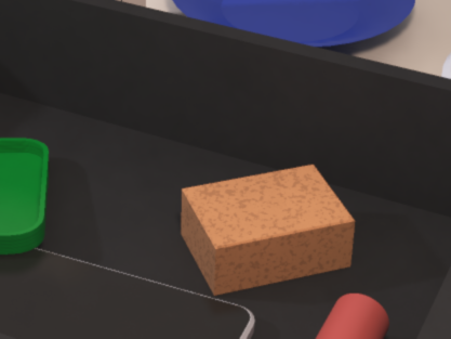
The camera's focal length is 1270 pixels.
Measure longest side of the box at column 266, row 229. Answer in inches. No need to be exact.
3

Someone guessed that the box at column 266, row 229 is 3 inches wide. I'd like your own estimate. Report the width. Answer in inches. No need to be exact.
2

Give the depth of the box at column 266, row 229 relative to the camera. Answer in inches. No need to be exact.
23

